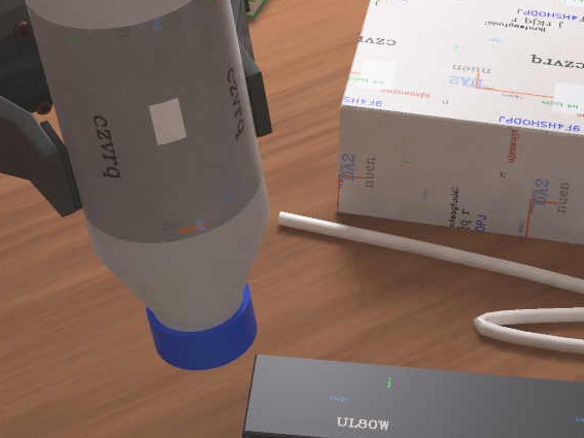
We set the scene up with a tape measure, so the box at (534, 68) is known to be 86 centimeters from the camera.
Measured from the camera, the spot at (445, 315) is 82.2 centimeters away.
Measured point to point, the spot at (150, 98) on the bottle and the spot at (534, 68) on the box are 42.3 centimeters apart.
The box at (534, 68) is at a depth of 86 centimeters.
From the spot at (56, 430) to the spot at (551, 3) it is 31.9 centimeters.
